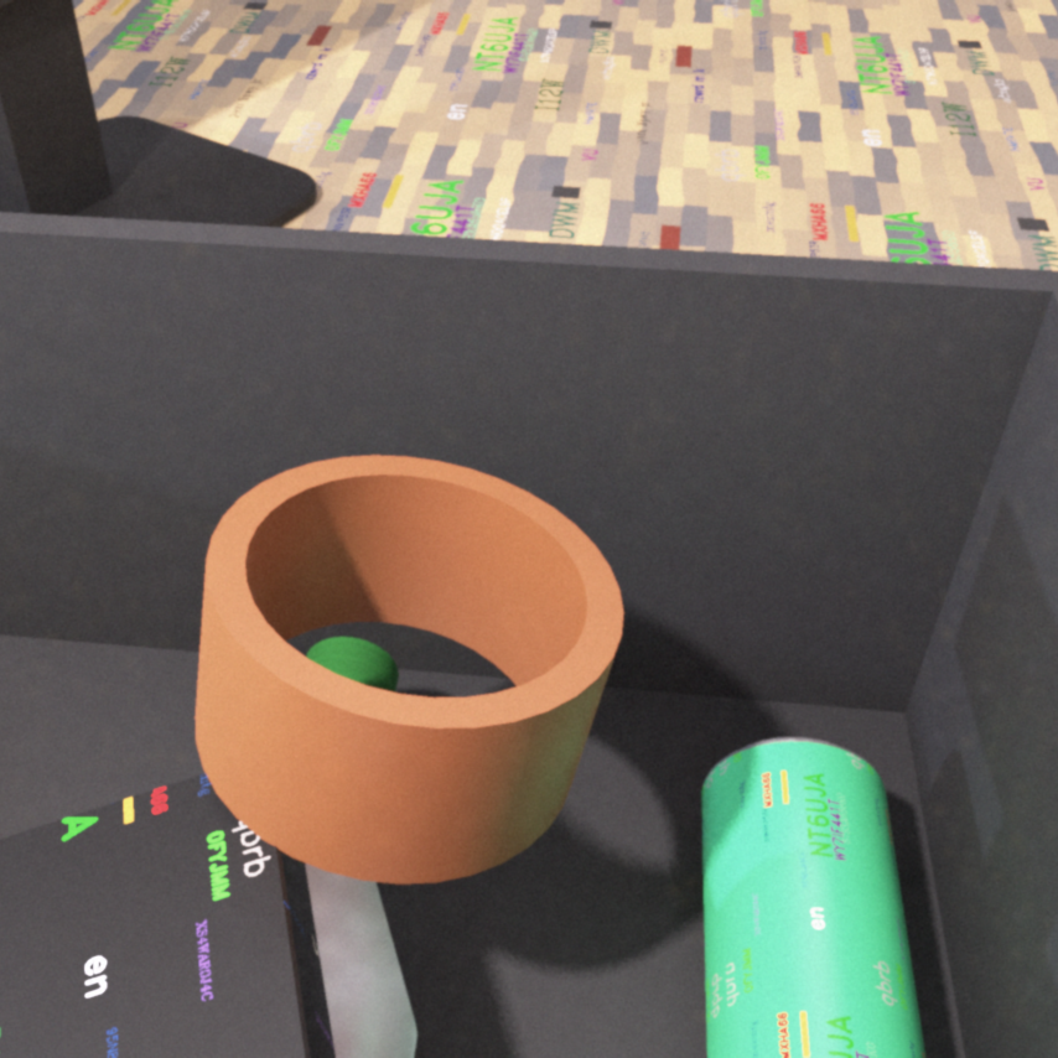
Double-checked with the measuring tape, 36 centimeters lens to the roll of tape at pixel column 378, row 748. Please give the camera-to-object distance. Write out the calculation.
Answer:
Distance ≈ 36.0 cm (your figure)
No estimate is needed, so the answer is 36.0 cm.
